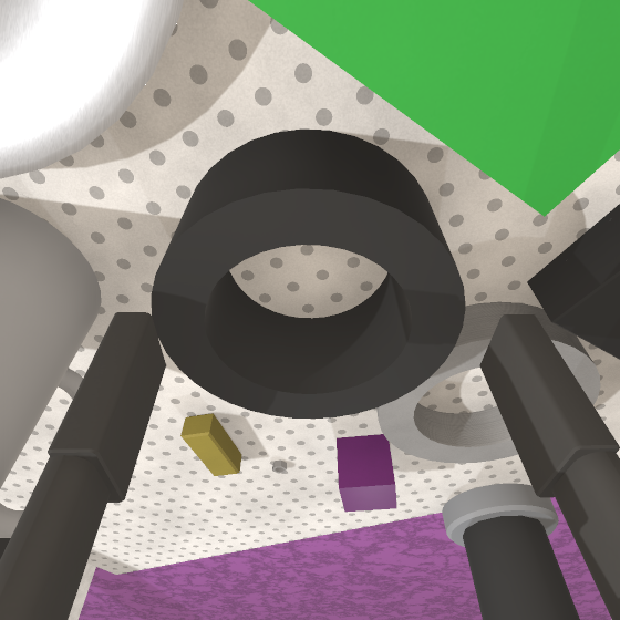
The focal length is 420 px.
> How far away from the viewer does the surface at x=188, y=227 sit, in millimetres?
128 mm
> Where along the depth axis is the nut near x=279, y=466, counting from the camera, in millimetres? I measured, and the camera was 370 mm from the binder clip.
310 mm
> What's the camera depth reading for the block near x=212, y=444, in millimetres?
269 mm
